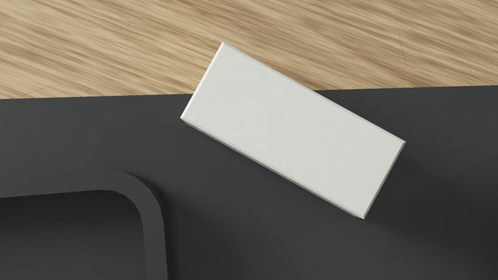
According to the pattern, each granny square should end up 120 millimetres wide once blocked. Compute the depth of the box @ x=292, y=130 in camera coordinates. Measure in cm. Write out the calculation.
Physical size ≈ 3.0 cm
Edge pixels: (271, 170), (314, 91)
Size in the image = sqrt((314 - 271)^2 + (170 - 91)^2) = 90 px
Focal length ≈ 840 px
Distance from the camera = focal length * physical size / size in the image = 840 * 3.0 / 90 = 28.0 cm
